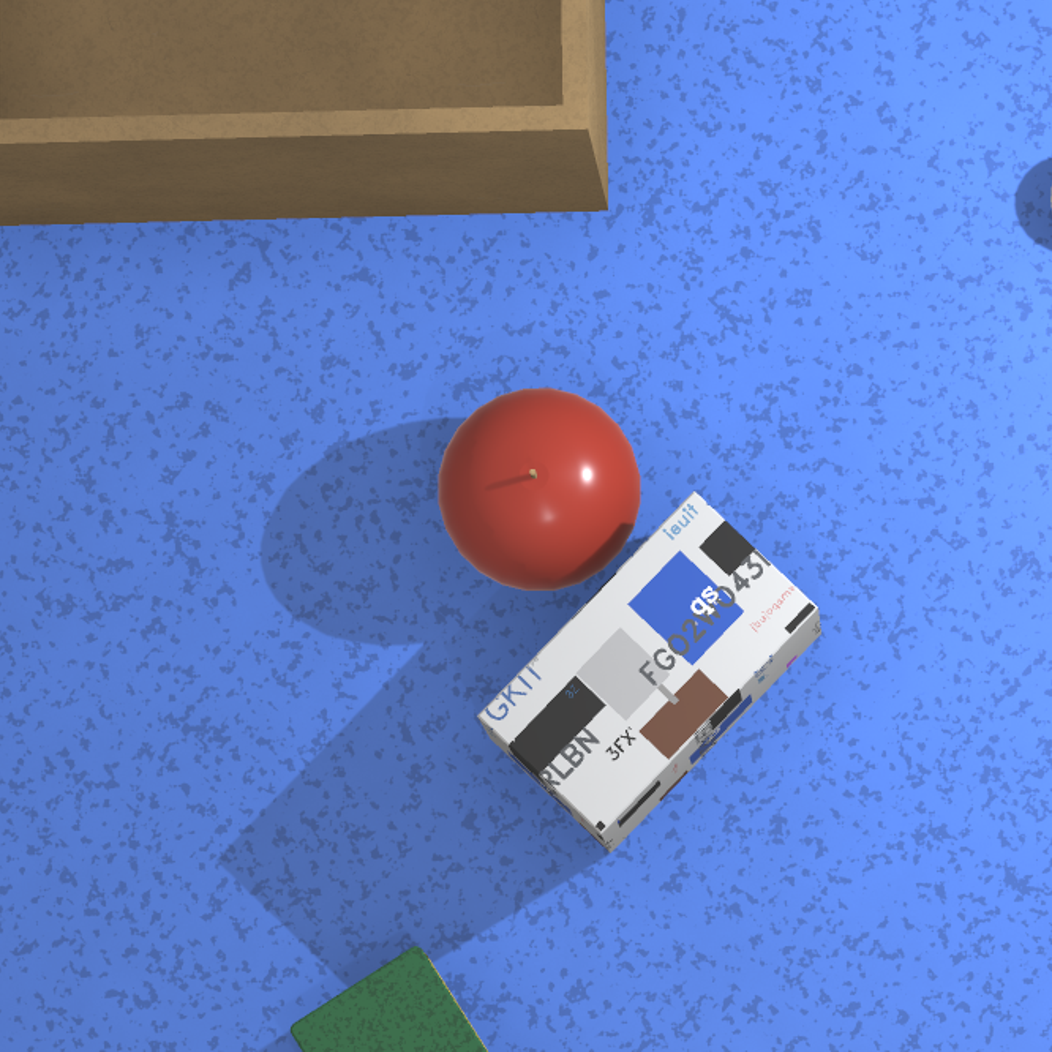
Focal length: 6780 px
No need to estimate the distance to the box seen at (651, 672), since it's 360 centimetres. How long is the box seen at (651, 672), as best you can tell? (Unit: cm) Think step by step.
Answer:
Depth = 360.0 cm (given)
Edge pixels: (542, 786), (762, 557)
Span in pixels = sqrt((762 - 542)^2 + (786 - 557)^2) = 318 px
Real span = depth * span in pixels / focal length = 360.0 * 318 / 6780 = 16.9 cm
